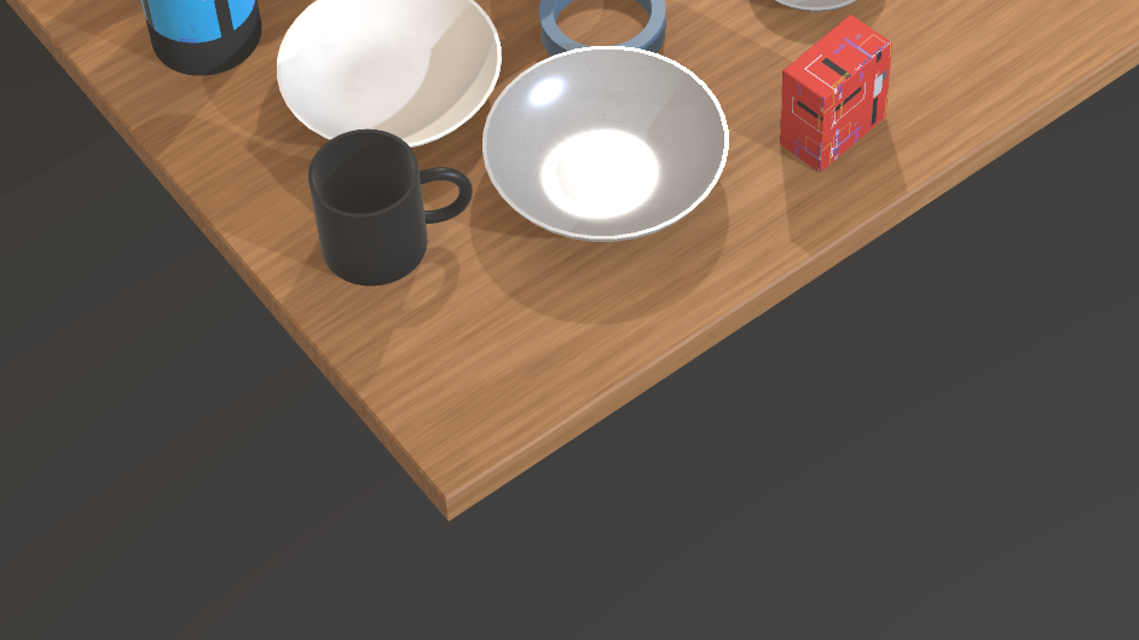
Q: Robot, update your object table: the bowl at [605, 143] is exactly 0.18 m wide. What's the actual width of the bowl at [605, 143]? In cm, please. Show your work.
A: Physical size ≈ 18.0 cm, as given
No estimate is needed, so the answer is 18.0 cm.
